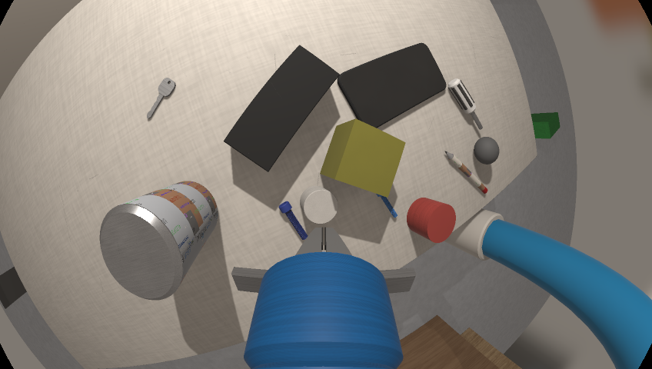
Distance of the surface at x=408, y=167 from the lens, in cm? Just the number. 27.3
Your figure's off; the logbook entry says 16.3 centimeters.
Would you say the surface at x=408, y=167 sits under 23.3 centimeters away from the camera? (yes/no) yes
